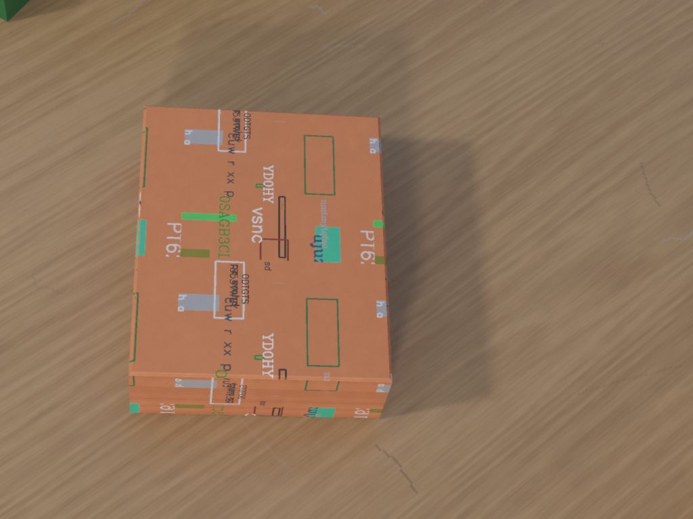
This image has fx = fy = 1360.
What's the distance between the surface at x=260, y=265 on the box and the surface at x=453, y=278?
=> 67 millimeters
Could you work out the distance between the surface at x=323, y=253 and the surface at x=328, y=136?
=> 40 millimeters
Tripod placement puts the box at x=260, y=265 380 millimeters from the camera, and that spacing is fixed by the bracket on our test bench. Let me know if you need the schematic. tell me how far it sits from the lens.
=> 380 millimeters
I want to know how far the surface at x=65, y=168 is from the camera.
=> 419 millimeters
